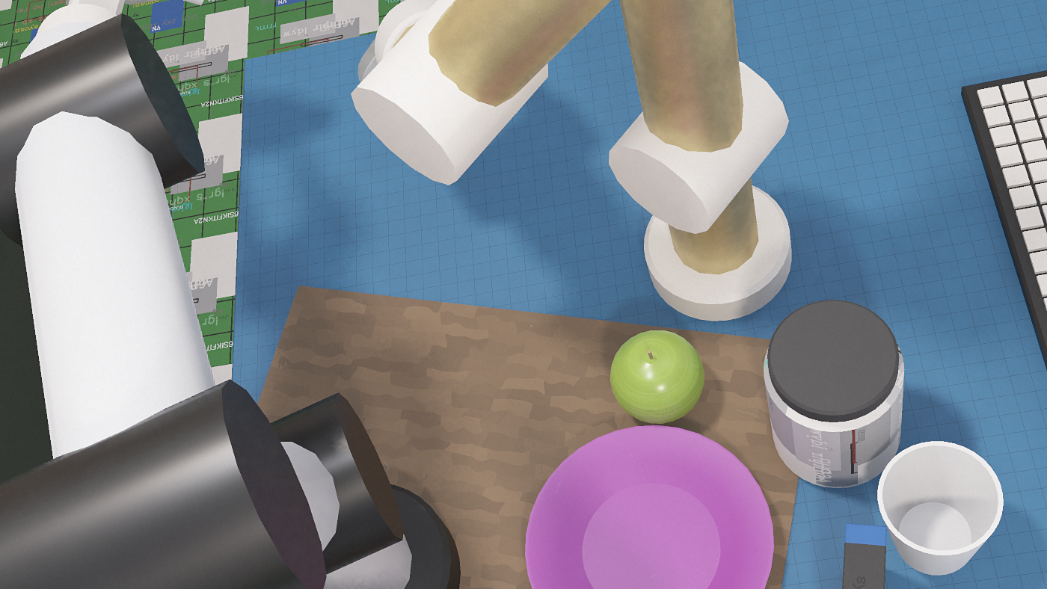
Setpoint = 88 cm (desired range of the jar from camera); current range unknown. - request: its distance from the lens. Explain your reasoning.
True size: about 8.5 cm
Edges: (766, 393), (903, 393)
Size in the image = 903 - 766 = 137 px
Focal length: about 1360 px
Distance from the camera = focal length * true size / size in the image = 1360 * 8.5 / 137 = 84.4 cm
